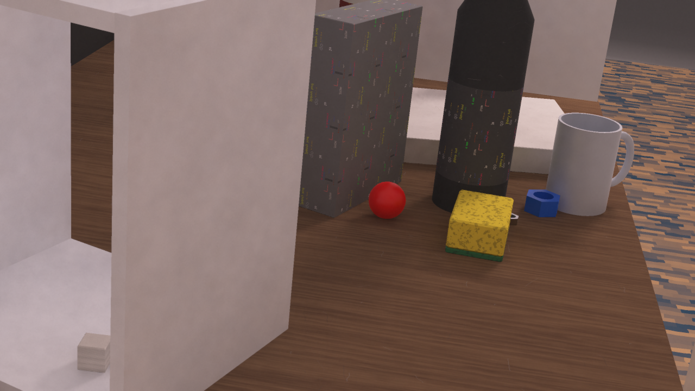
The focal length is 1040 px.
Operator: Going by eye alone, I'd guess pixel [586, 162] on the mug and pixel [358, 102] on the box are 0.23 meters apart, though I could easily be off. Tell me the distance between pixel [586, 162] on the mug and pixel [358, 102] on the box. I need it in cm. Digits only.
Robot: 29.3
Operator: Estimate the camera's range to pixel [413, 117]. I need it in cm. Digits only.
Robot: 145.7
